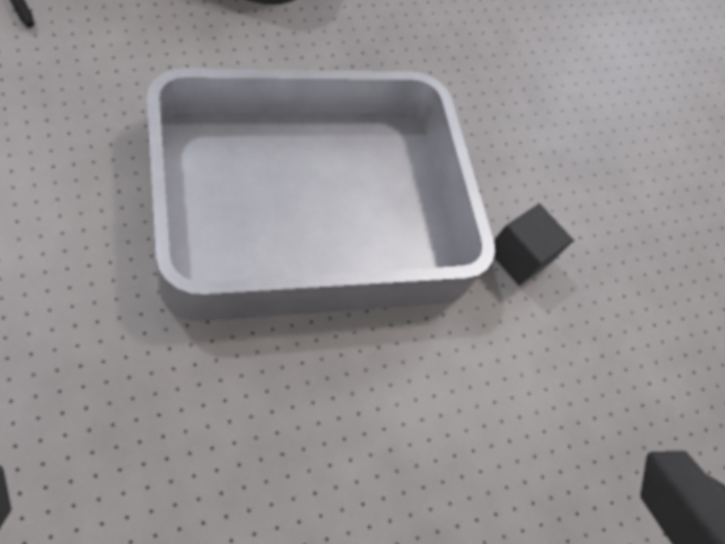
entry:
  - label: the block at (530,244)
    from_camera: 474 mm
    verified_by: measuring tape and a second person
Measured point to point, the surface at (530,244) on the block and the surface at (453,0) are 270 mm apart.
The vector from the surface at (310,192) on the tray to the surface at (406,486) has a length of 209 mm.
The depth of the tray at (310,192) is 490 mm.
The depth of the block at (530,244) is 474 mm.
